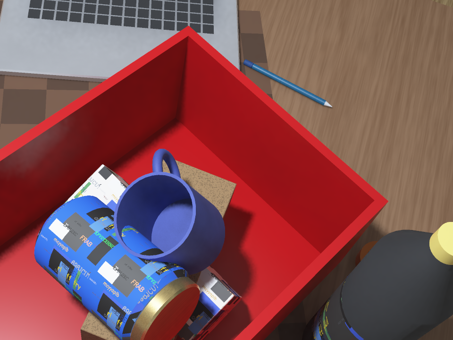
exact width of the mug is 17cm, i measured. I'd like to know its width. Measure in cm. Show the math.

True size ≈ 17.0 cm, as given
So the width is 17.0 cm.
